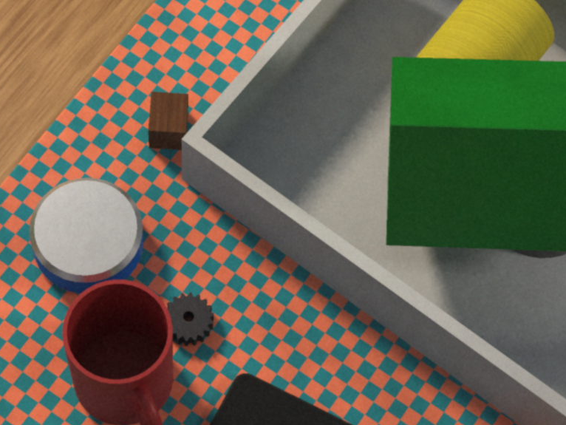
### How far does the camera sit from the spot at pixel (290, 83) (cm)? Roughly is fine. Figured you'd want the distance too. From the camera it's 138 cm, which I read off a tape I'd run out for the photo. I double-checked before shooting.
138 cm

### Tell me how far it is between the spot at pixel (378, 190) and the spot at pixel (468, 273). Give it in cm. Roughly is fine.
11 cm

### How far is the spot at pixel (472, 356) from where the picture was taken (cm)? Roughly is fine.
122 cm

